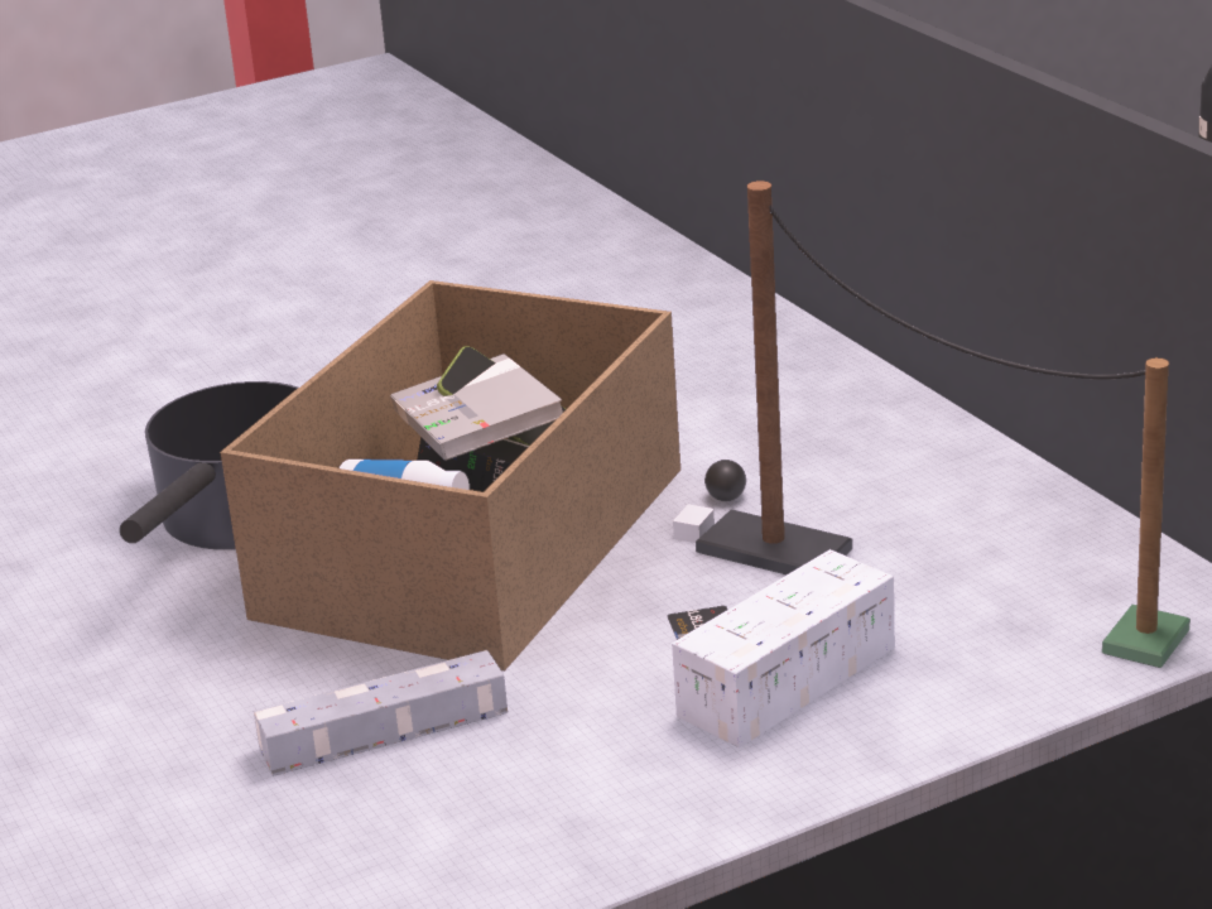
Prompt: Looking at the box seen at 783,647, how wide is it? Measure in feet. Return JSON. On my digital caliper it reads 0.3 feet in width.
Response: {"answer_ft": 0.3}

